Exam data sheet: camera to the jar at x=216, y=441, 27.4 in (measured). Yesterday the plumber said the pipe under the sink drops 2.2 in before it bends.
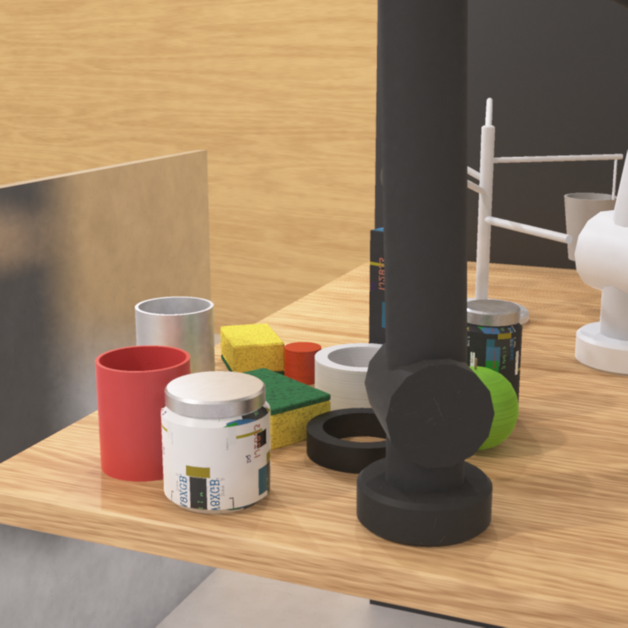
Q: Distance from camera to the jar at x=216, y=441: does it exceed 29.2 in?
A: nope
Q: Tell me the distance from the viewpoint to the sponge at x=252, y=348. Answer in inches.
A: 39.3
